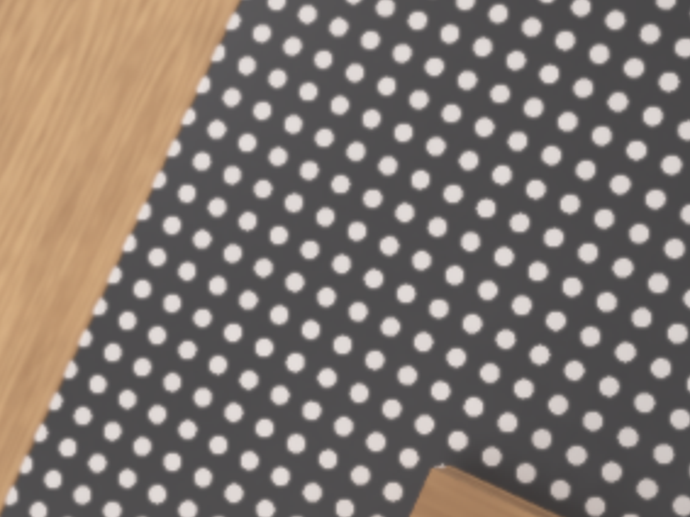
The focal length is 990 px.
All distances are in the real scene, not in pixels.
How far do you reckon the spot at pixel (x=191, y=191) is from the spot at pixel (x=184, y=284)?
3cm
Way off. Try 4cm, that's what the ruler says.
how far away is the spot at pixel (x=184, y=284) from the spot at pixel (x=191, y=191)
4cm
